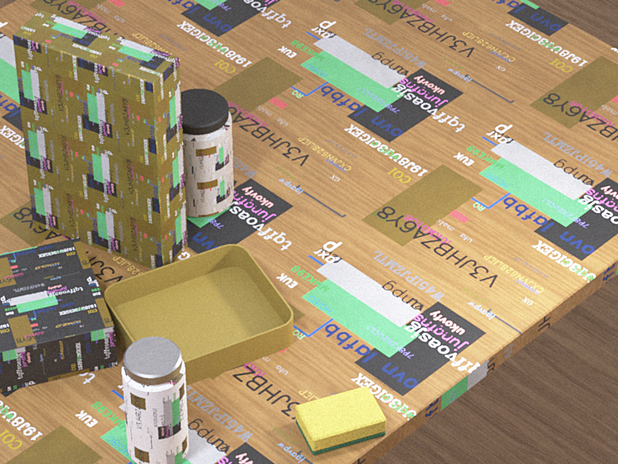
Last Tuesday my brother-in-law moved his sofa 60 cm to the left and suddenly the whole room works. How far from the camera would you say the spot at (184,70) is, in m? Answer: 2.92
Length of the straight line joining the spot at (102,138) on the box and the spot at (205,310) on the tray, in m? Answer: 0.23
